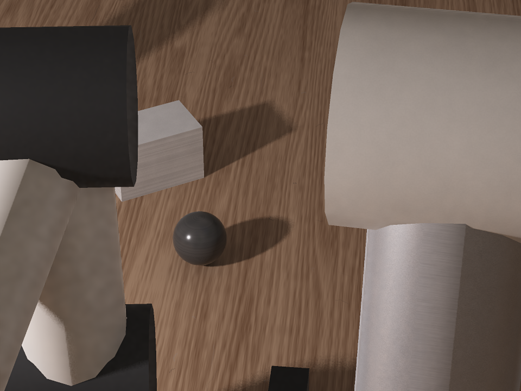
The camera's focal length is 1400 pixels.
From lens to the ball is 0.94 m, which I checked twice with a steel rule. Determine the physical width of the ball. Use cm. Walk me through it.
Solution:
Distance from the camera ≈ 94.0 cm (given)
Edges: (172, 238), (226, 238)
Apparent size = 226 − 172 = 54 px
Physical size = distance from the camera × apparent size / focal length = 94.0 × 54 / 1400 = 3.6 cm
